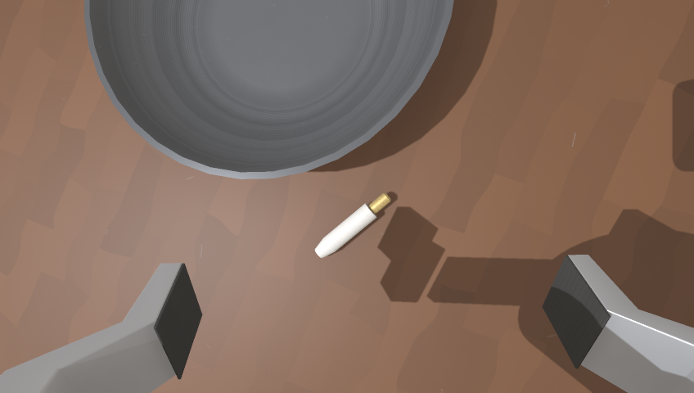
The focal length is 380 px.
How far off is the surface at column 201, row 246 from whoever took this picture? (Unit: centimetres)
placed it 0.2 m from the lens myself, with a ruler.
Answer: 20 cm
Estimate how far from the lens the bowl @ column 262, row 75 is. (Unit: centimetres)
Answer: approximately 19.2 cm
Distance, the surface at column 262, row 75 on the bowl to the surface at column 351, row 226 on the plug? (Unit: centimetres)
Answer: approximately 8.8 cm
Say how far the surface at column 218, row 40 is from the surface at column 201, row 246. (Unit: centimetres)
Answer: approximately 10.7 cm
